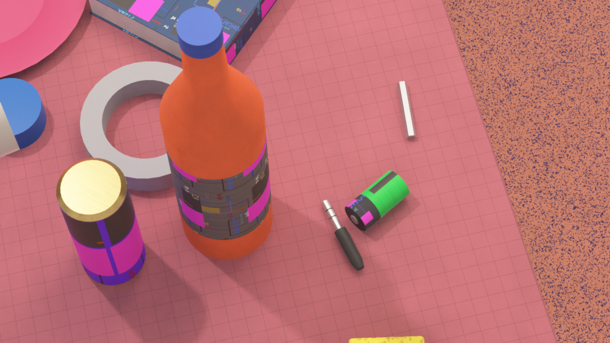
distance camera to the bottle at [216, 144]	103.9cm.
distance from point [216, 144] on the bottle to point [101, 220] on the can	11.6cm.
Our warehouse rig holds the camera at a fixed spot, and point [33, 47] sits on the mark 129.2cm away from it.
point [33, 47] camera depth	129.2cm.
